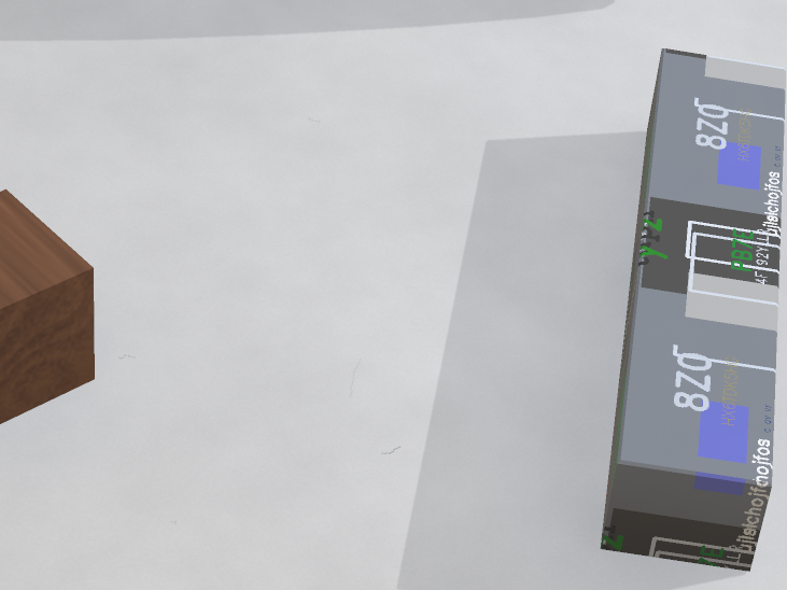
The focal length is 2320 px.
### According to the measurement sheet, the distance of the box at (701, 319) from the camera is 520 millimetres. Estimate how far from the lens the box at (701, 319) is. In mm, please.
520

